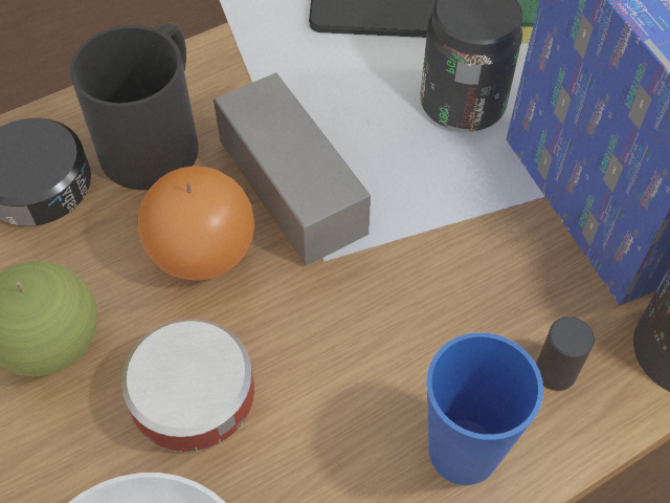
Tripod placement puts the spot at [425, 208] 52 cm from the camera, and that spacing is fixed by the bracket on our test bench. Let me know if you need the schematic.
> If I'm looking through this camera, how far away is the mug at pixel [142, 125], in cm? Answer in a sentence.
The depth is 48.3 cm.
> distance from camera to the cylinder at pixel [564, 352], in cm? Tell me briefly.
42.8 cm.
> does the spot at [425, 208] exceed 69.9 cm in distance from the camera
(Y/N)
N
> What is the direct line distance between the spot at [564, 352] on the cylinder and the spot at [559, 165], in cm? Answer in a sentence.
I get 11.5 cm.
